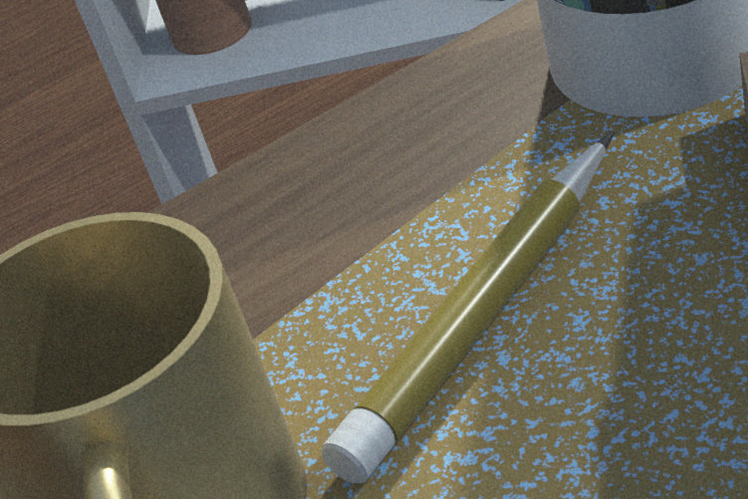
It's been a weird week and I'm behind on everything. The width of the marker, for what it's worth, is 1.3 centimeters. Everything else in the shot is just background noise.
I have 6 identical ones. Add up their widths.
7.8 centimeters

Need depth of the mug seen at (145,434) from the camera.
30.8 centimeters

